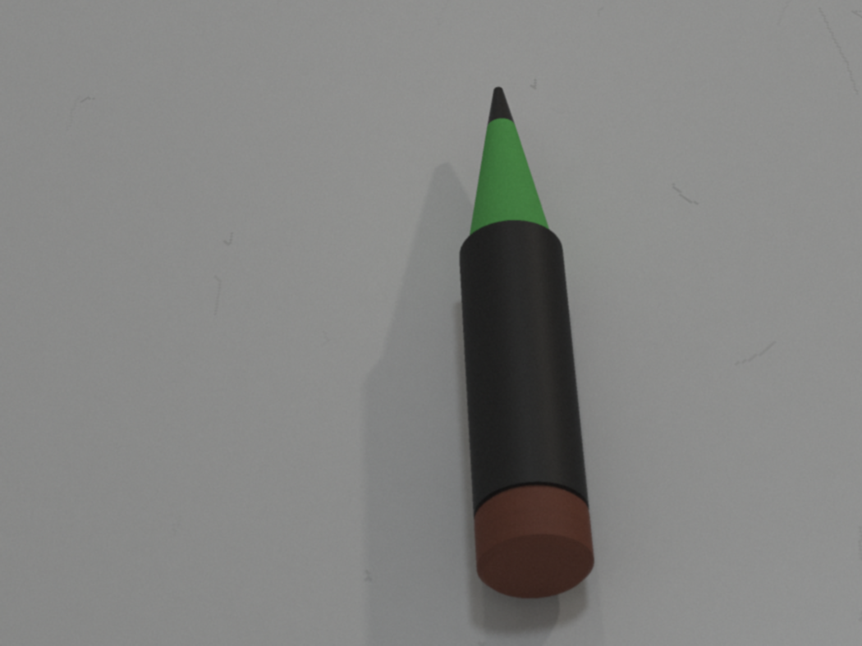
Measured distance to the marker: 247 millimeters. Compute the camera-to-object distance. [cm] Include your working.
Depth = 24.7 cm, as given
No estimate is needed, so the answer is 24.7 cm.
